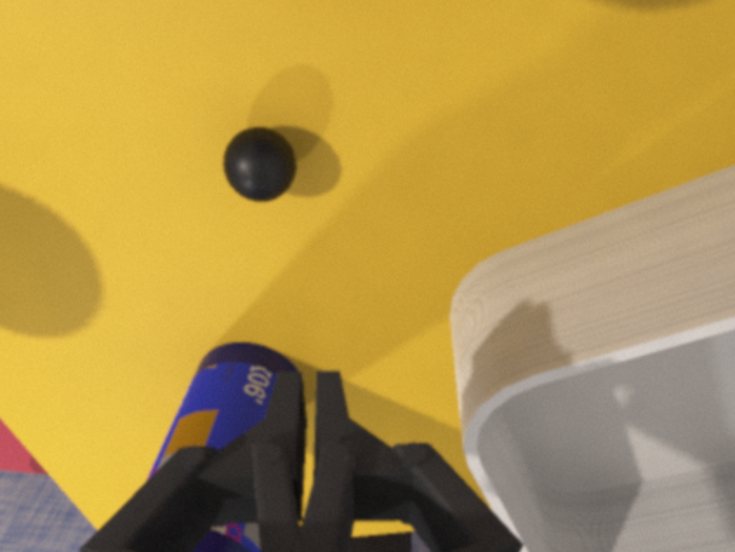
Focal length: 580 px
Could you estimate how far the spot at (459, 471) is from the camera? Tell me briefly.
Maybe 30.2 centimeters.
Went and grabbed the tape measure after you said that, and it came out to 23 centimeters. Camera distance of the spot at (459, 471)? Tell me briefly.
23 centimeters from the camera.
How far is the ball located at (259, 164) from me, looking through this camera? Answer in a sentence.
That's 14.8 centimeters.
